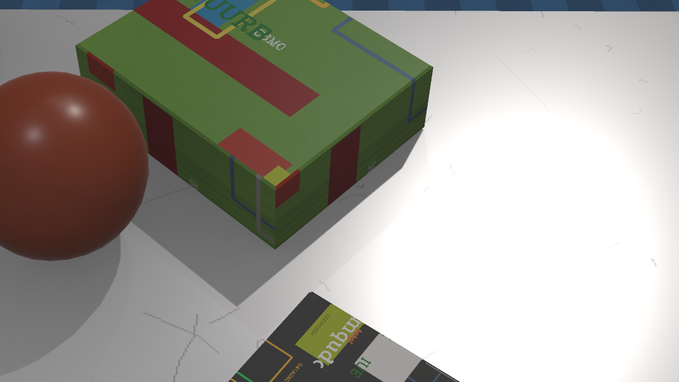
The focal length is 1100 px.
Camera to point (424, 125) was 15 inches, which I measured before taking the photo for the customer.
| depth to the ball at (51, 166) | 12 inches |
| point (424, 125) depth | 15 inches |
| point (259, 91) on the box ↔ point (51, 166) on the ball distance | 3 inches |
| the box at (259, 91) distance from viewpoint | 14 inches |
